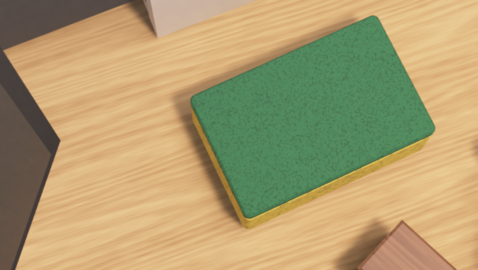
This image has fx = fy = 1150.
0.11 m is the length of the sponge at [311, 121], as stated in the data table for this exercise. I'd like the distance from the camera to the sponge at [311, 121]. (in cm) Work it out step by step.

Real span = 11.0 cm (your figure)
Edges: (214, 165), (408, 75)
Span in pixels = sqrt((408 - 214)^2 + (165 - 75)^2) = 214 px
Distance = focal length * real span / span in pixels = 1150 * 11.0 / 214 = 59.1 cm
